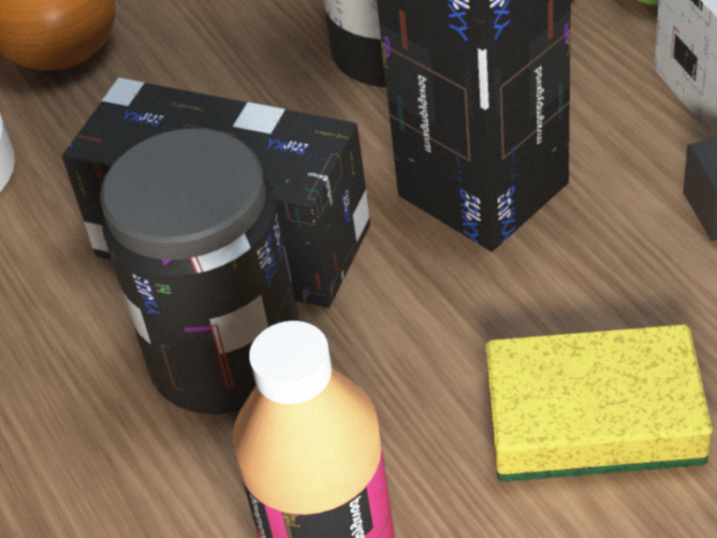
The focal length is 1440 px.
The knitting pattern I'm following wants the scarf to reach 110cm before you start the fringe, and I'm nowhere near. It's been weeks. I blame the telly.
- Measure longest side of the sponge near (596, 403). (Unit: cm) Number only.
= 10.5
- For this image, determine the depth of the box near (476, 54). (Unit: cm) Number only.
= 71.2
